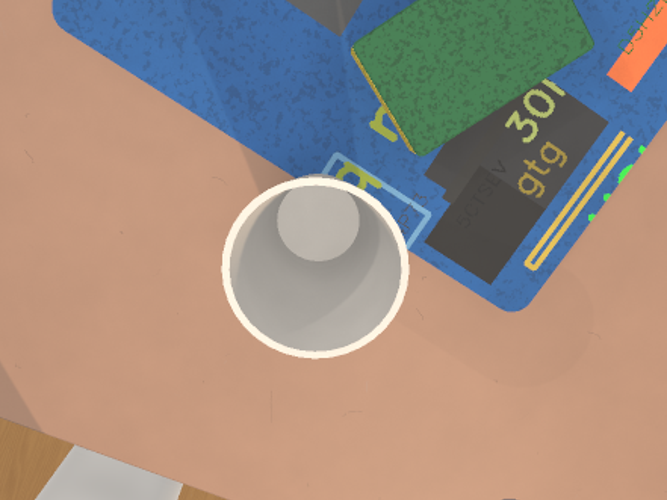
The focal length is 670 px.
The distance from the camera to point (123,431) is 40 centimetres.
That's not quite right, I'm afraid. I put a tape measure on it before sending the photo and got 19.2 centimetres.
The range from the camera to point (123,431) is 19.2 centimetres.
